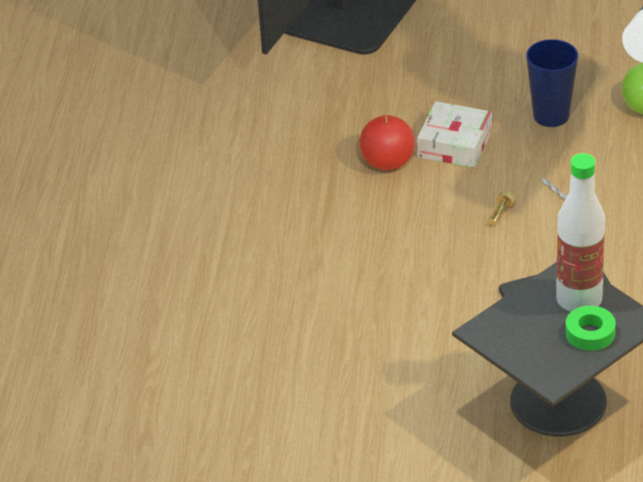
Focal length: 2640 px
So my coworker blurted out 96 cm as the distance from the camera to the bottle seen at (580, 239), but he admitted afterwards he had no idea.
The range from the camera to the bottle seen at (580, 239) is 334 cm.
